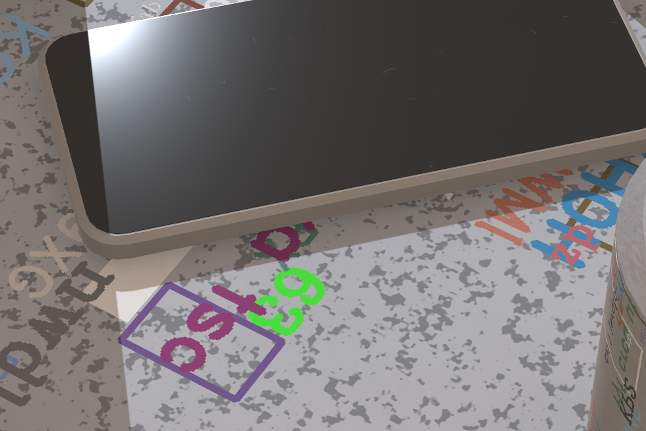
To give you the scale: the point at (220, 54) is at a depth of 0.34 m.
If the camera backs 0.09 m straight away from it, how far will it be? 0.43 m
